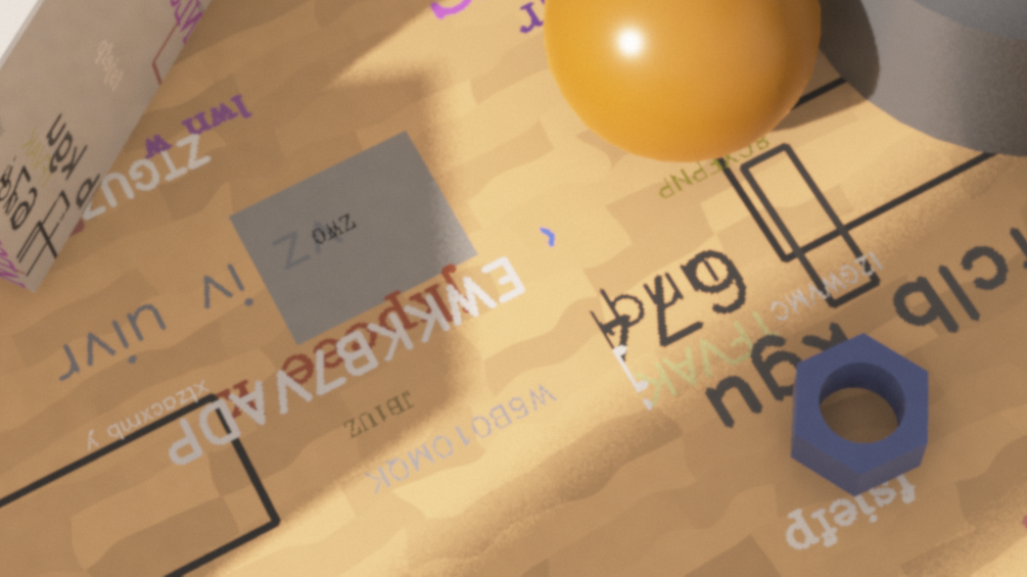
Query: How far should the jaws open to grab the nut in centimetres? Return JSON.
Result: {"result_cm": 2.6}
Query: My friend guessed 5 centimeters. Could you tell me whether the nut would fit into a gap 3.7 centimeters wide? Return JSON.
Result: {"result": true}
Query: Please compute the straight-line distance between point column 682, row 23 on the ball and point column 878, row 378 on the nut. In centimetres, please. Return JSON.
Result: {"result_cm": 8.1}
